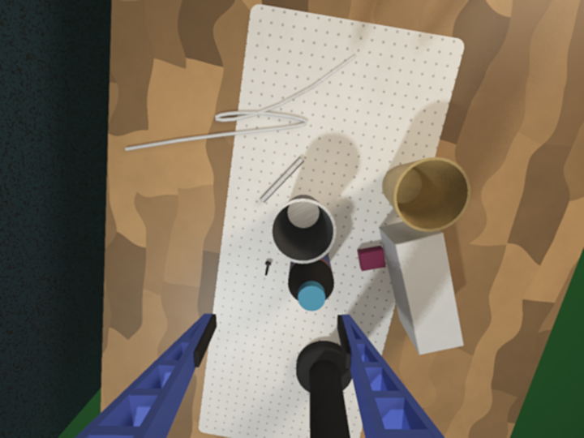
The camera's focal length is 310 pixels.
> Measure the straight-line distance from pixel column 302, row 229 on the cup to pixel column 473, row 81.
298 mm.
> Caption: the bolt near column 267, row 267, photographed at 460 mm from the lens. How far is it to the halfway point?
230 mm.
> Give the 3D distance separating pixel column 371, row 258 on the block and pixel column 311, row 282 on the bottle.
135 mm.
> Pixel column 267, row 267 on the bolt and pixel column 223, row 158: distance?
171 mm.
